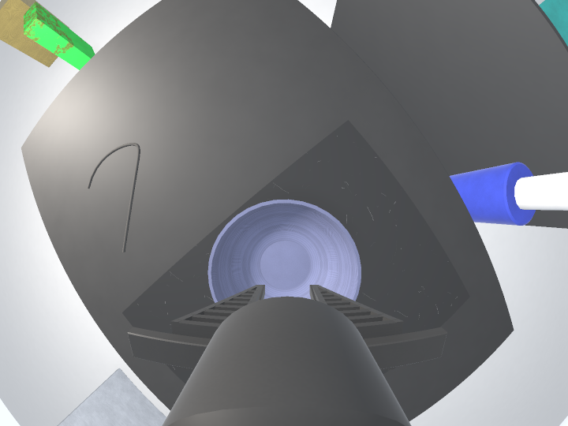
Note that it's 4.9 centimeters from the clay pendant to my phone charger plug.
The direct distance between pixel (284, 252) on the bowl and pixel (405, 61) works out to 59.2 centimeters.
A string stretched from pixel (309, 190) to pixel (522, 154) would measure 49.7 centimeters.
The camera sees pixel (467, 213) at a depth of 26.8 centimeters.
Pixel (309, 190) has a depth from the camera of 26.9 centimeters.
